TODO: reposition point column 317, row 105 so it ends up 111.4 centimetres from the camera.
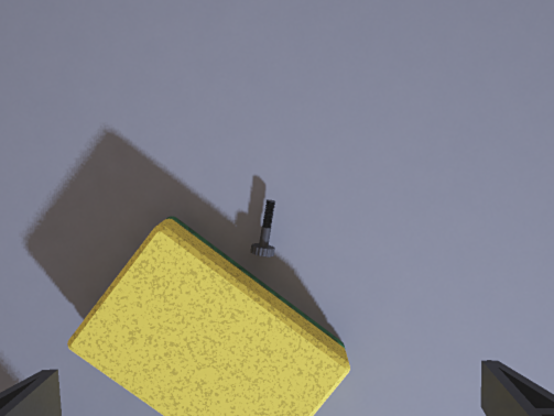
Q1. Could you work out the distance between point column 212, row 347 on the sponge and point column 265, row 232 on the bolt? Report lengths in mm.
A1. 48 mm

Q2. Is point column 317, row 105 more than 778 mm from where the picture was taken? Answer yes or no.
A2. no

